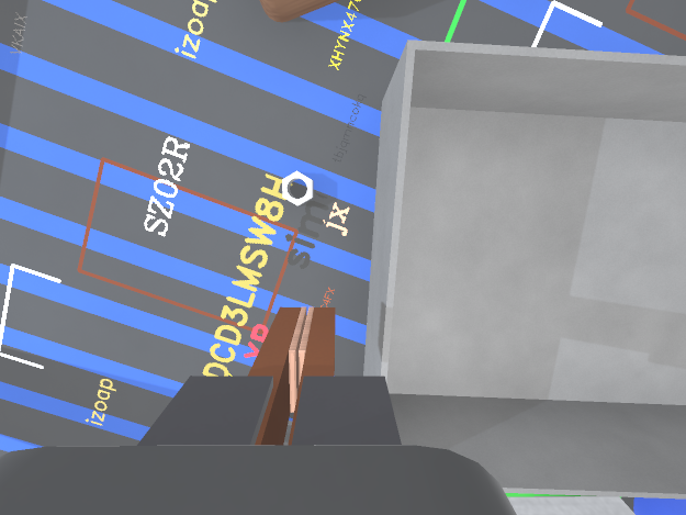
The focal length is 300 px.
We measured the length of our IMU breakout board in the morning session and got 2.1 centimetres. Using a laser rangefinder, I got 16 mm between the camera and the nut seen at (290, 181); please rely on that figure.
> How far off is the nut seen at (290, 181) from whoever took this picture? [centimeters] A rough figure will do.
I think there's been a mix-up: it looks like 16 centimetres, not 16 mm.
